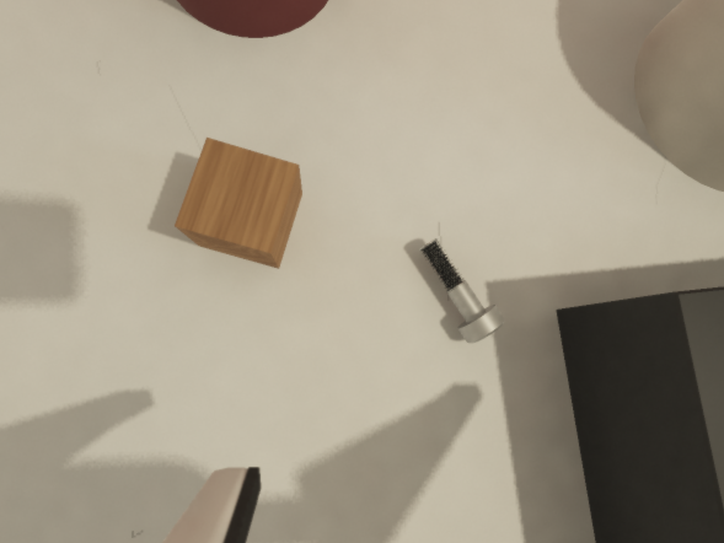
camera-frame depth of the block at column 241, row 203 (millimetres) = 140
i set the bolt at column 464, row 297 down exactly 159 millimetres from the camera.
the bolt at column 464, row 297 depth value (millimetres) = 159
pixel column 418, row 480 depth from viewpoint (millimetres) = 160
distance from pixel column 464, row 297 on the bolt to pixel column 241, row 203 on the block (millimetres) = 78
